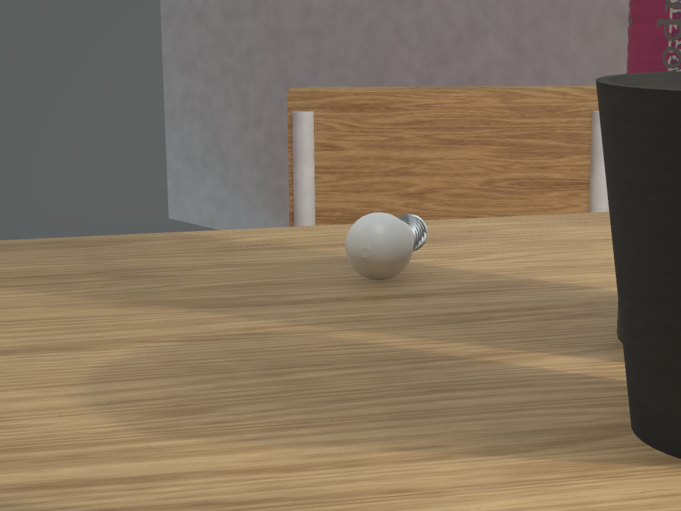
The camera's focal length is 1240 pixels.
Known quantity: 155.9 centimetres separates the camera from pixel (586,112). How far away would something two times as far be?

311.8 centimetres

